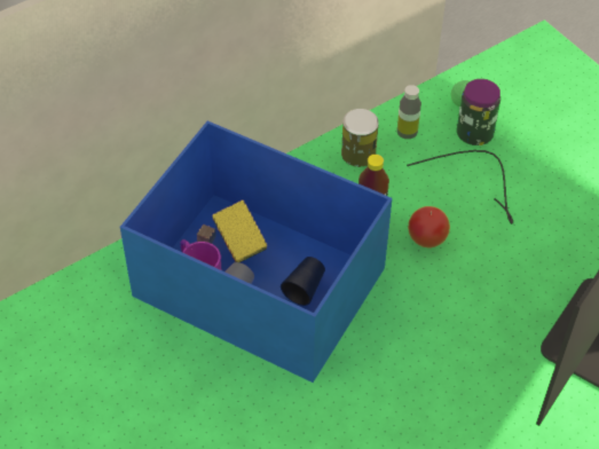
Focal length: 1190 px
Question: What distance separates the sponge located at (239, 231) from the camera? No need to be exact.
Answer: 2.3 metres

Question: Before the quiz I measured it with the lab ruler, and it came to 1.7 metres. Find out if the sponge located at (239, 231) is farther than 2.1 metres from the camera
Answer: No

